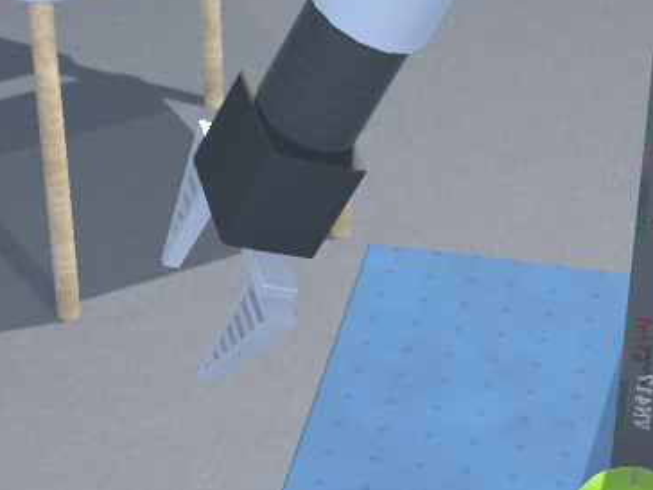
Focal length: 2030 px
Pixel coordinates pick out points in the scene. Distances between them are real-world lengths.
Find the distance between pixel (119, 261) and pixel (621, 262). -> 0.643 meters
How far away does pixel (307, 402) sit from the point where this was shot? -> 2.353 meters
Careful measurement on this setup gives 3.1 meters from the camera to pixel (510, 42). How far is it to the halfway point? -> 1.55 meters
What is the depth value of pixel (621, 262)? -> 2.606 meters
